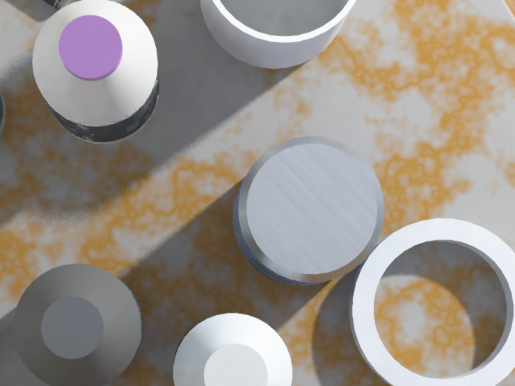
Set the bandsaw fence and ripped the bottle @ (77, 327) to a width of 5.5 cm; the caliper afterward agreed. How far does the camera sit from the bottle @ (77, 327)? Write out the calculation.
Real size = 5.5 cm (from the question)
Endpoints: (29, 285), (125, 369)
Apparent size = √((125 − 29)² + (369 − 285)²) = 128 px
Focal length ≈ 2160 px
Depth = focal length × real size ÷ apparent size = 2160 × 5.5 ÷ 128 = 92.8 cm
